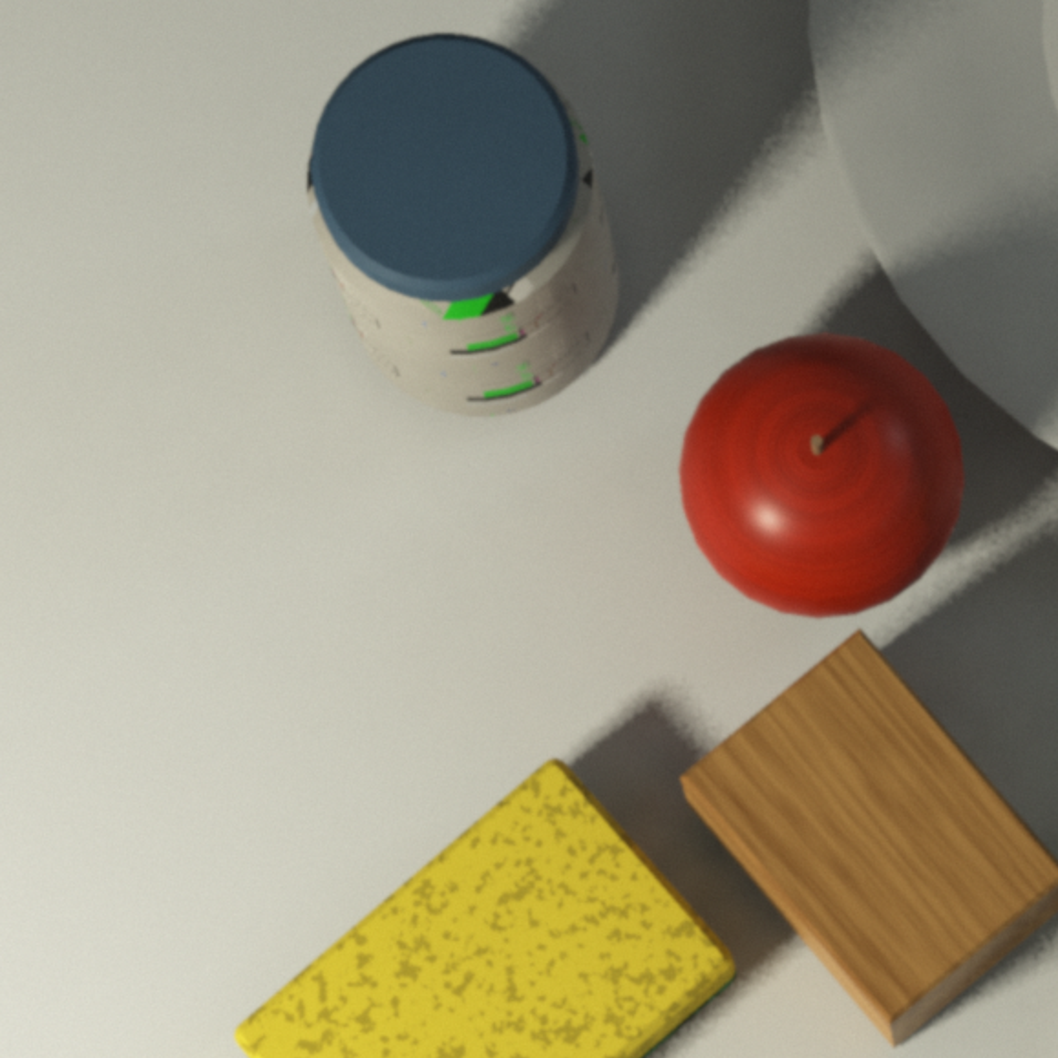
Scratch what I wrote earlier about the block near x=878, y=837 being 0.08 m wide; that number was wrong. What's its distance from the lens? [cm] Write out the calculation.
Actual size: about 5.5 cm
Edge pixels: (782, 916), (969, 758)
Apparent size = sqrt((969 - 782)^2 + (916 - 758)^2) = 245 px
Focal length: about 8130 px
Depth = focal length * actual size / apparent size = 8130 * 5.5 / 245 = 182.5 cm
